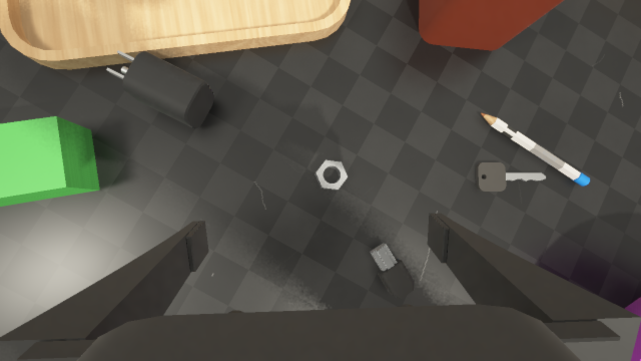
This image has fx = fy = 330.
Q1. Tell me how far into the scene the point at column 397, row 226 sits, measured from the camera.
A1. approx. 241 millimeters

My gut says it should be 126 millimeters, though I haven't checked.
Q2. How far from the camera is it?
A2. approx. 241 millimeters

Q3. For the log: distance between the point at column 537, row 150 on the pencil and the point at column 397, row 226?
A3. approx. 122 millimeters

